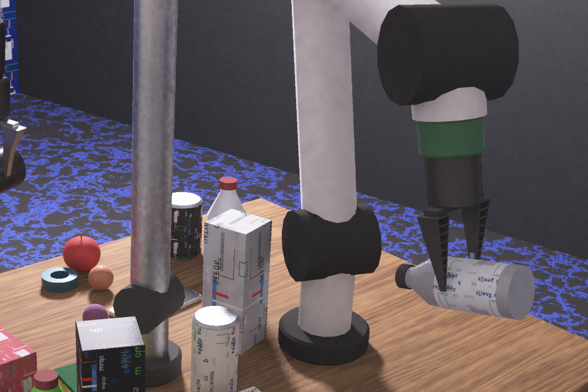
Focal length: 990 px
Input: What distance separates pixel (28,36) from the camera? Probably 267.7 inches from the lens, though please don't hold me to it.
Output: Approx. 215.2 inches.
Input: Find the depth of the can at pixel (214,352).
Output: Approx. 53.5 inches.
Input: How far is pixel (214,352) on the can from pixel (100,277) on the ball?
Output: Approx. 15.2 inches.
